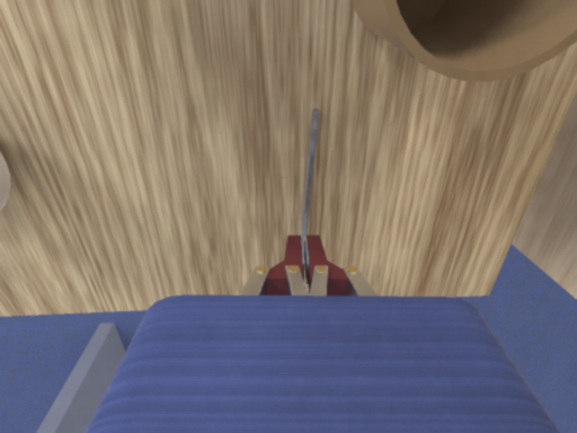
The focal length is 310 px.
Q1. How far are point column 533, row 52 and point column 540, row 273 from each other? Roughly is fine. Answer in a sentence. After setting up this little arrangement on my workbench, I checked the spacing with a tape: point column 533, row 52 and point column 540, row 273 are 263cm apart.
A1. From point column 533, row 52 to point column 540, row 273 it is 263cm.

